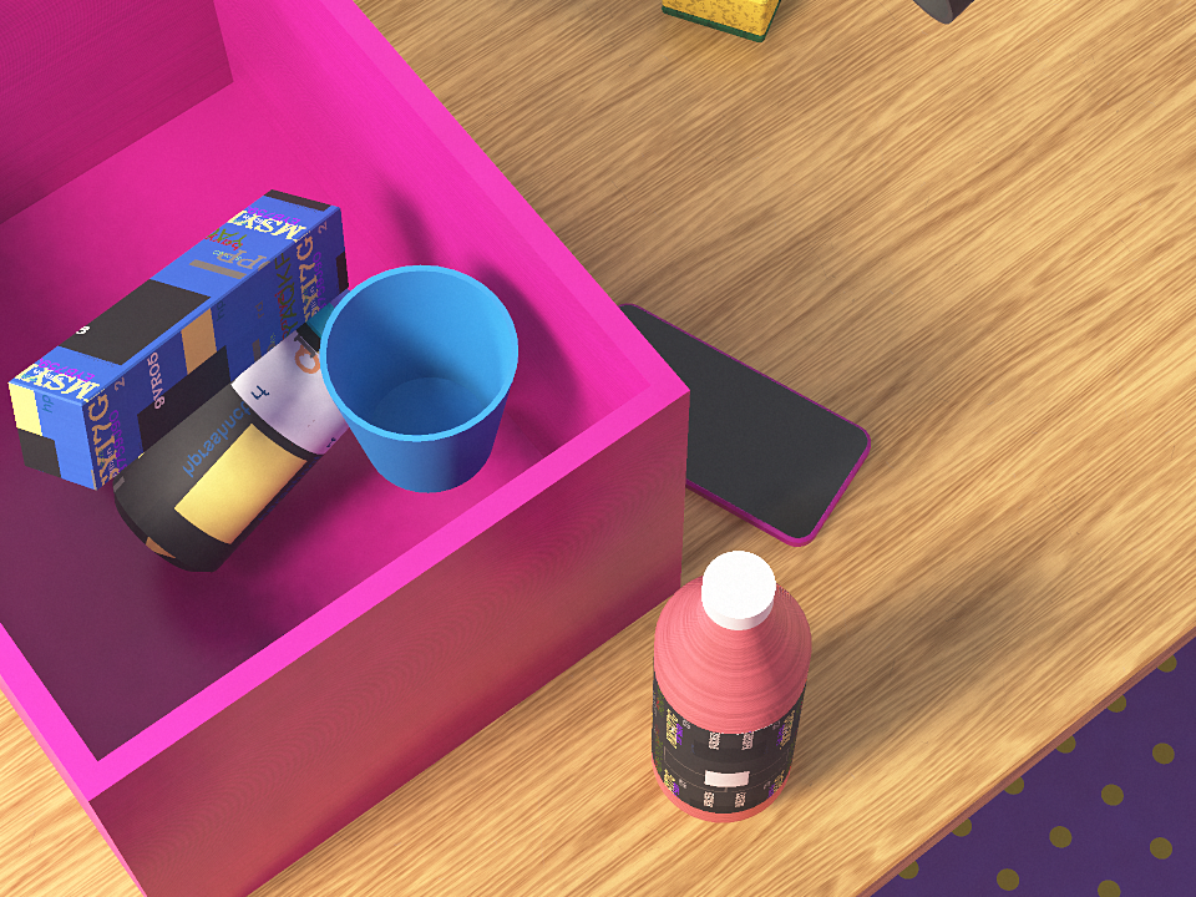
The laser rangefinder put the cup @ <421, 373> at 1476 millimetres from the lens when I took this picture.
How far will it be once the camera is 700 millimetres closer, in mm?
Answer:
776
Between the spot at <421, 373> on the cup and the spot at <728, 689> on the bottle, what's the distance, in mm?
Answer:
290
